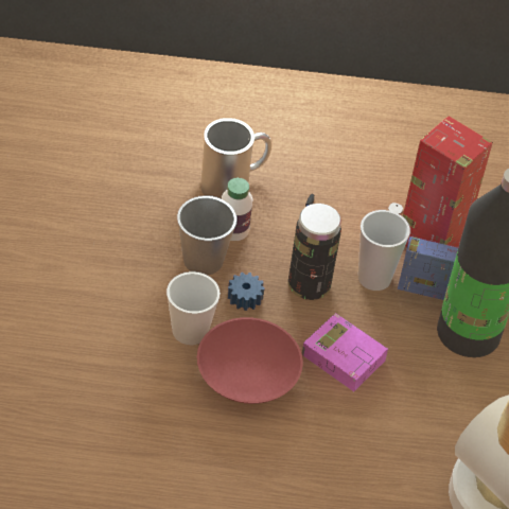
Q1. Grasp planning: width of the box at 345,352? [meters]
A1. 0.09

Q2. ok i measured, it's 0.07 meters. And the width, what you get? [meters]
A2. 0.07

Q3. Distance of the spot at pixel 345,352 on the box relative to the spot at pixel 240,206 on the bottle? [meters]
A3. 0.2

